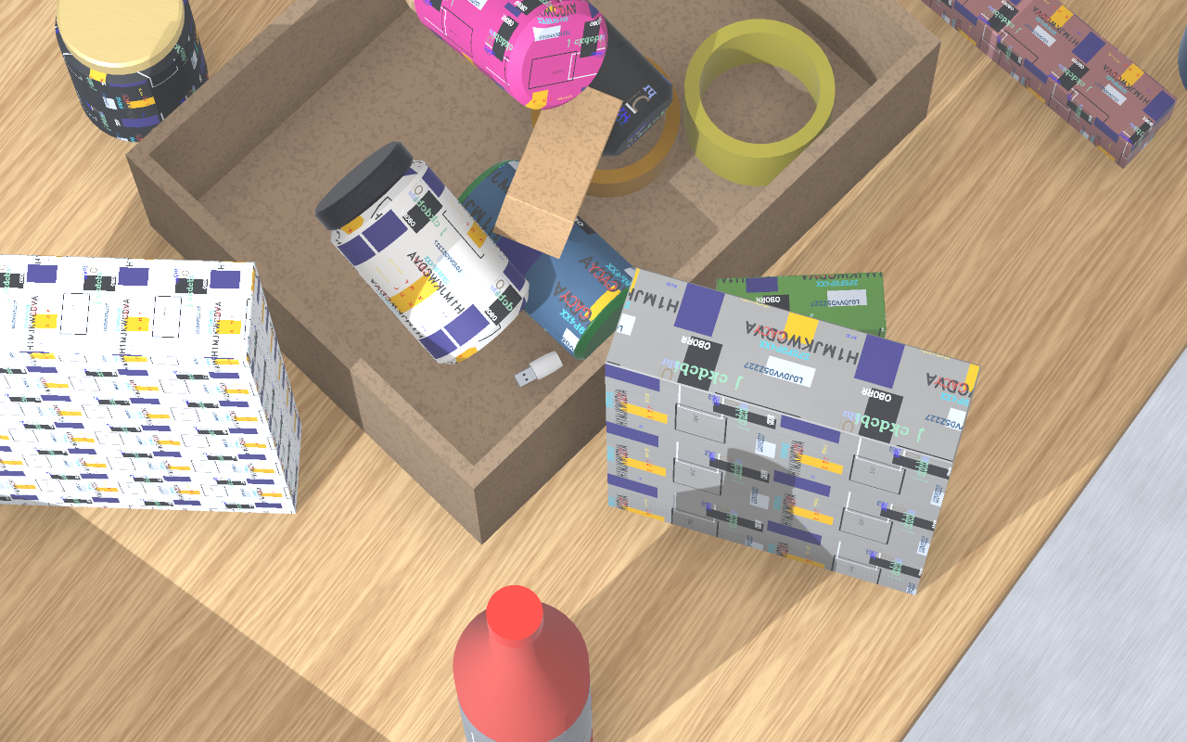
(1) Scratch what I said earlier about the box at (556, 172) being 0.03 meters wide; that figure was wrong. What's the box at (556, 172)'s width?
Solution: Width-wise, the box at (556, 172) comes in at 0.04 meters.
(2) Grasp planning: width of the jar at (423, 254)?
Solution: The width across the jar at (423, 254) works out to 0.07 meters.
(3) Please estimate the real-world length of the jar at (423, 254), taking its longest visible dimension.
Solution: Along its longest axis, the jar at (423, 254) measures 0.13 meters.
